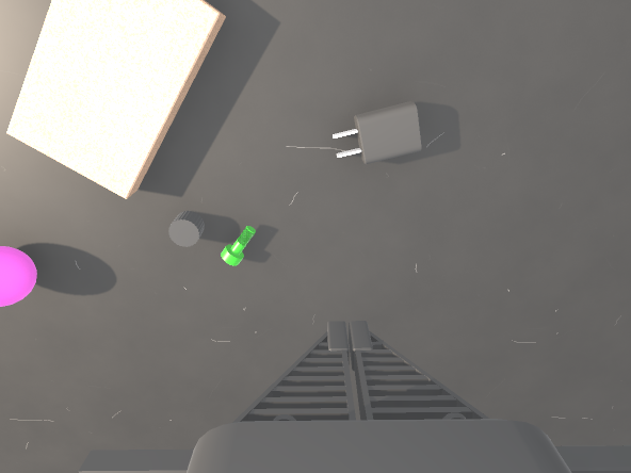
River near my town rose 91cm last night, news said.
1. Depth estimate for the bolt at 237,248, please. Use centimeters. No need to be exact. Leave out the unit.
28
